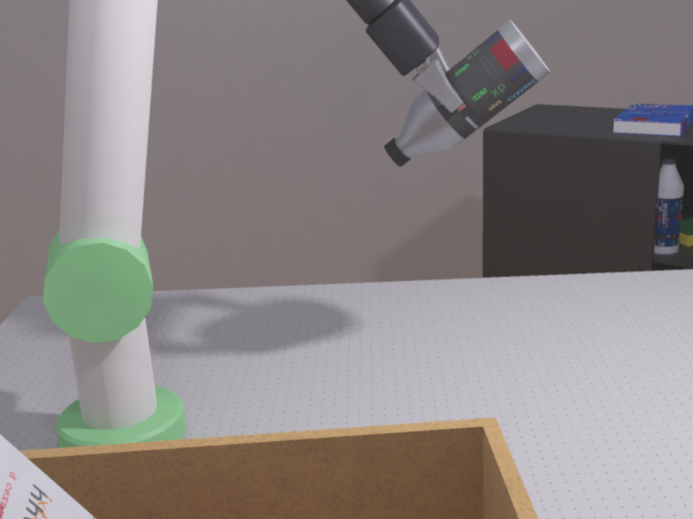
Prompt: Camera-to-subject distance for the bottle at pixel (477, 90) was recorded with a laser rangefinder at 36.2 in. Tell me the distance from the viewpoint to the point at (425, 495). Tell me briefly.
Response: It's 26 in away.

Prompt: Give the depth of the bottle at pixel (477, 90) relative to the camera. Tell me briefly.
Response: It's 36.2 in, as stated.

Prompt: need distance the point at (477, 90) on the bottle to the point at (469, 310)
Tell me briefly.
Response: I get 17 in.

